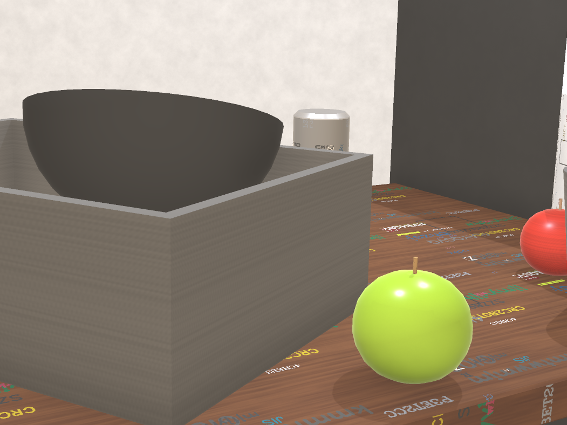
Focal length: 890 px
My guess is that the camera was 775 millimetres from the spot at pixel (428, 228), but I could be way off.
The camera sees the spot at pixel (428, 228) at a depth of 961 millimetres.
